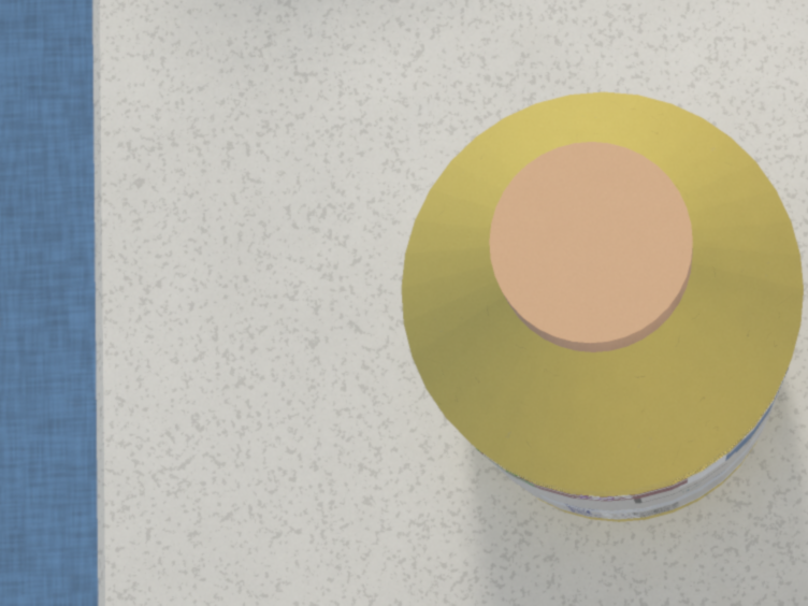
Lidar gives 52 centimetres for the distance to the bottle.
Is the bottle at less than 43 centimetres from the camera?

no

